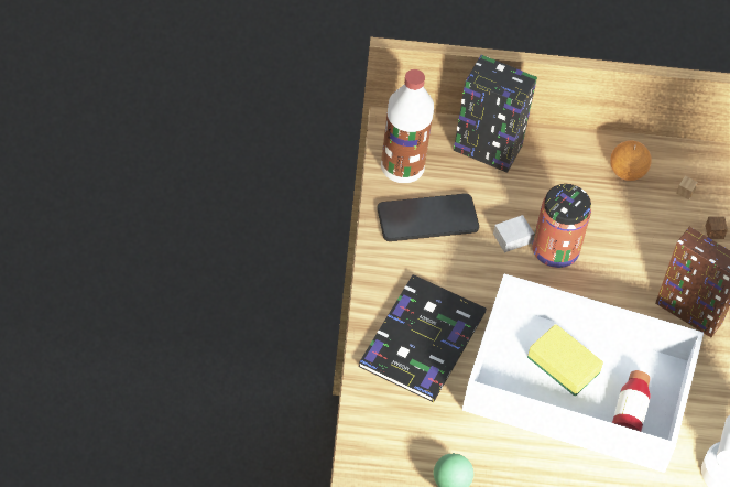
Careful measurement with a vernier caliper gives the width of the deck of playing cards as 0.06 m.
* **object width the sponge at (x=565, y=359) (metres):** 0.07
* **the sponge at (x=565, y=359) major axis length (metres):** 0.1
